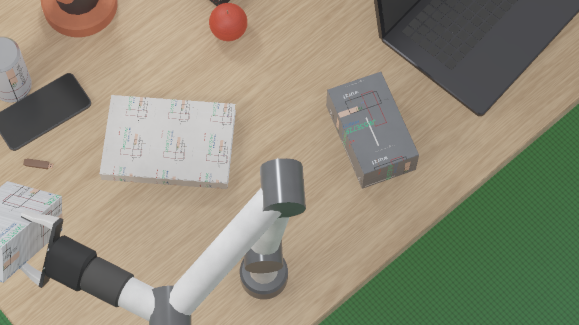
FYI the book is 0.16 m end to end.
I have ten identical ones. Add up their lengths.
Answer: 1.6 m.
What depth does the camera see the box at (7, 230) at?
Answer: Approx. 1.45 m.
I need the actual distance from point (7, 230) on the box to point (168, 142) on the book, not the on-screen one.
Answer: Approx. 0.33 m.
